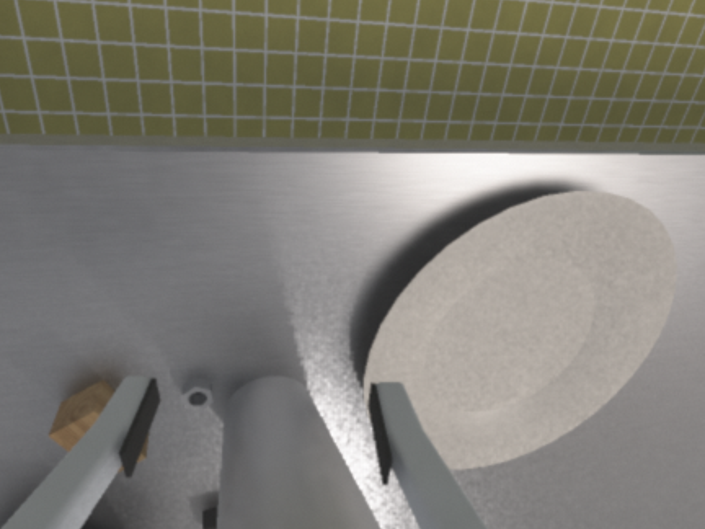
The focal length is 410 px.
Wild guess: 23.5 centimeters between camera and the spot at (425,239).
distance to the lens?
23.4 centimeters
